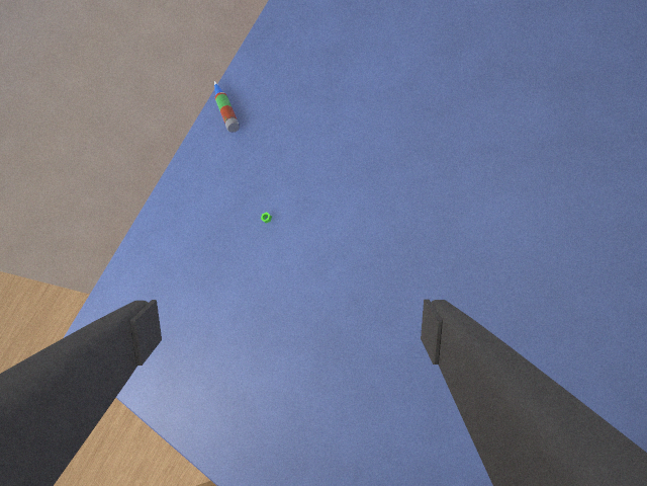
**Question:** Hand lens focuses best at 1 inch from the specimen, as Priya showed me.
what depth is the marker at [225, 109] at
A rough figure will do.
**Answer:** 18 inches.

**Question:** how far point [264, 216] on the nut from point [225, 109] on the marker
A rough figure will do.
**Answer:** 6 inches.

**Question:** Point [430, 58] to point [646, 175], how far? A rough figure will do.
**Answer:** 9 inches.

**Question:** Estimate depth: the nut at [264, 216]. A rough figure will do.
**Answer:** 16 inches.

